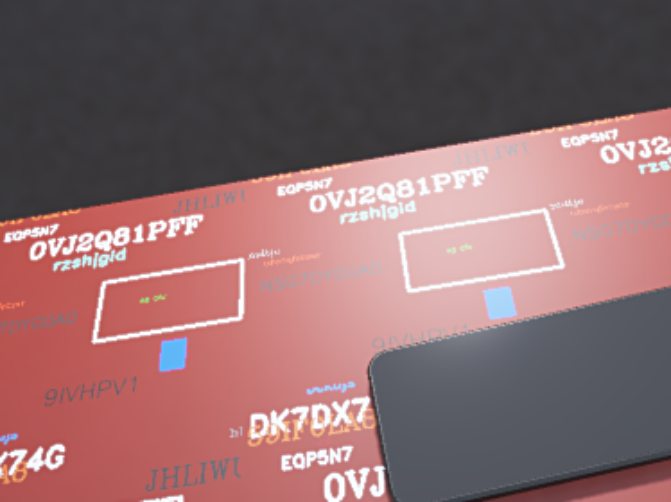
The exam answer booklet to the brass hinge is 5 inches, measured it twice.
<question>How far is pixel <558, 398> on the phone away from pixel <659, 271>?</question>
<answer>3.4 inches</answer>
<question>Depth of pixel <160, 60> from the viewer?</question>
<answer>31.3 inches</answer>
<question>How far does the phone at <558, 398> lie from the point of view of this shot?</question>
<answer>12.4 inches</answer>
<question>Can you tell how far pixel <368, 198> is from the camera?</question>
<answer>16.2 inches</answer>
